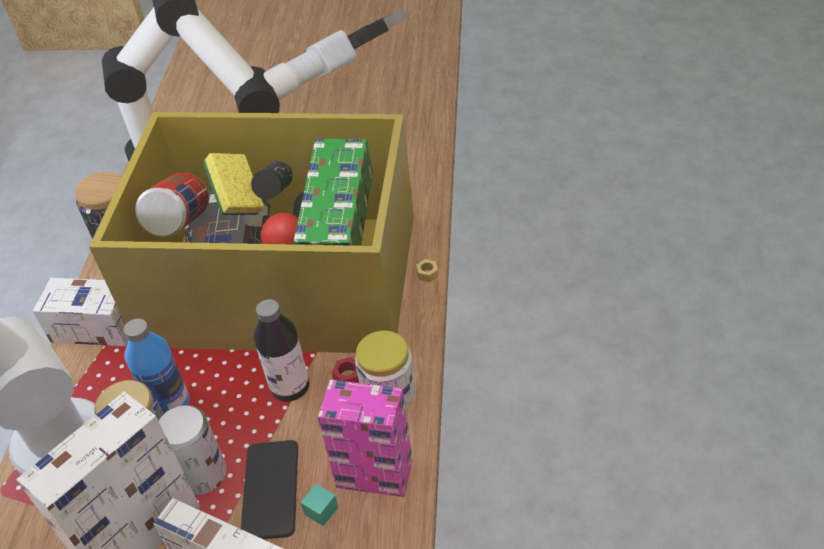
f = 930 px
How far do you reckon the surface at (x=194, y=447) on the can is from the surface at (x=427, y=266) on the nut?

19.6 inches

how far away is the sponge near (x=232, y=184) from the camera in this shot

53.8 inches

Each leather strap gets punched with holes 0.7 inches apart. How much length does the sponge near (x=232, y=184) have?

3.9 inches

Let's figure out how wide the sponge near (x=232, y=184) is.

2.5 inches

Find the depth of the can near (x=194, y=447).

46.2 inches

